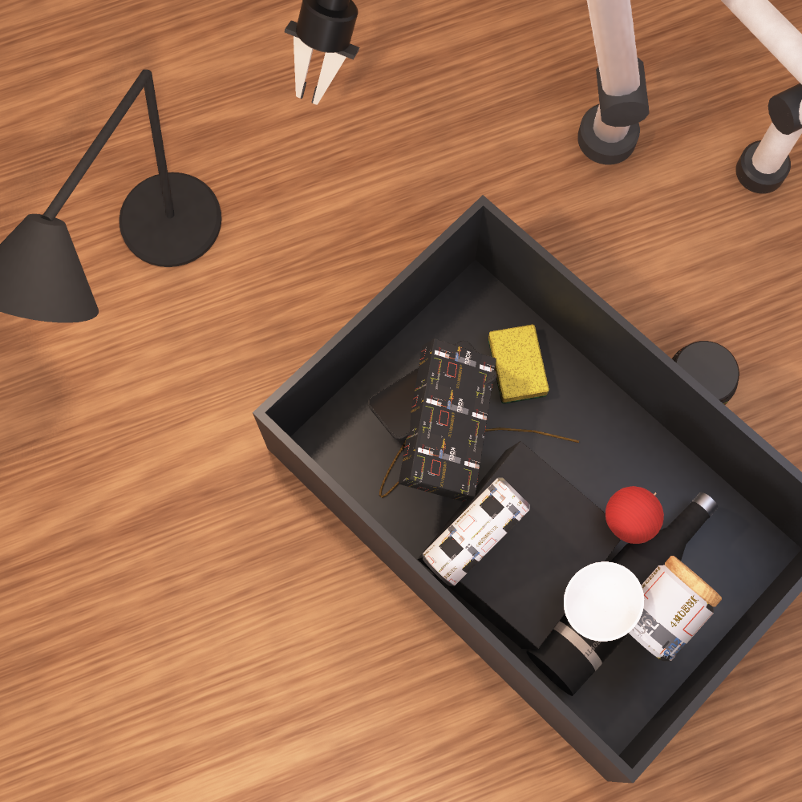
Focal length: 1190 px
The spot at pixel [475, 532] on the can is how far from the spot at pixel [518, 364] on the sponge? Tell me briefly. Straight line: 0.3 m.
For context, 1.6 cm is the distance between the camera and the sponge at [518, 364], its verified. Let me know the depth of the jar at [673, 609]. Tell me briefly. I'd say 1.37 m.
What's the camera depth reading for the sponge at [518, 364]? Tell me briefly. I think there's been a mix-up: it looks like 1.58 m, not 1.6 cm.
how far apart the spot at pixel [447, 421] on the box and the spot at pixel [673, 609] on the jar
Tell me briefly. Just about 0.34 m.
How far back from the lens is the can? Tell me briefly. It's roughly 1.38 m from the lens.
